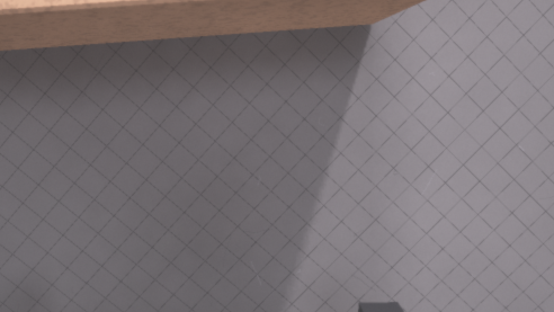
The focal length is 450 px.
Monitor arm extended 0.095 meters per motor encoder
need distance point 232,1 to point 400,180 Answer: 0.099 meters.
